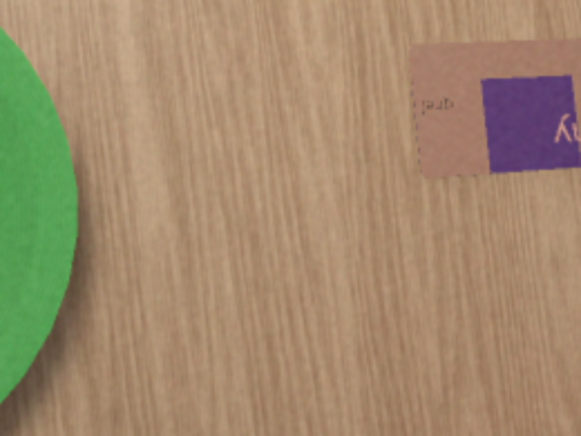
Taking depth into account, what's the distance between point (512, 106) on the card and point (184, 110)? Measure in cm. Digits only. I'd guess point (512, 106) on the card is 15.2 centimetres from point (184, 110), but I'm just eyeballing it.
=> 13.1
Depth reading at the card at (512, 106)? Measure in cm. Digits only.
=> 39.6
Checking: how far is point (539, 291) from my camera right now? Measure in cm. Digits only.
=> 39.2
